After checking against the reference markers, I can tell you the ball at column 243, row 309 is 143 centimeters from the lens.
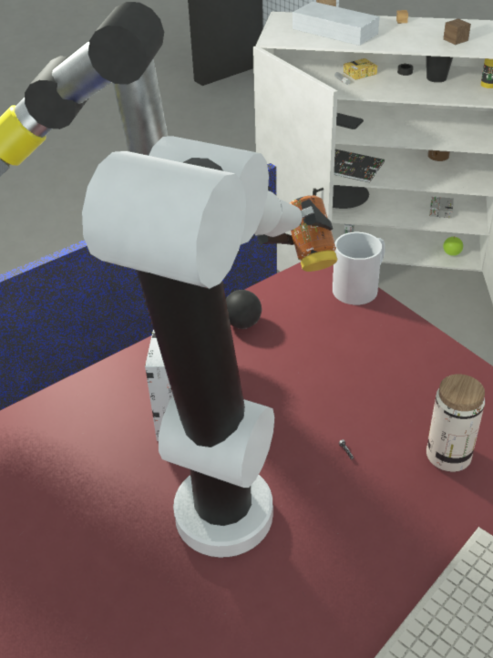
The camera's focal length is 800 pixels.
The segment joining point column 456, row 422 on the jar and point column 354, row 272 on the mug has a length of 42 centimeters.
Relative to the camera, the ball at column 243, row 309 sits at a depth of 143 centimeters.
